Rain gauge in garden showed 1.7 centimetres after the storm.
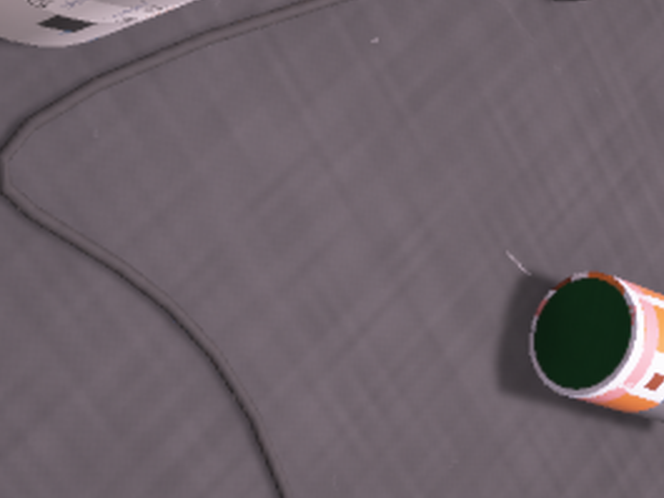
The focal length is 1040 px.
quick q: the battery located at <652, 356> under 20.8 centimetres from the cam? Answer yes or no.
No
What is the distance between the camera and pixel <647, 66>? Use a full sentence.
The distance from the camera to pixel <647, 66> is 32.2 centimetres.
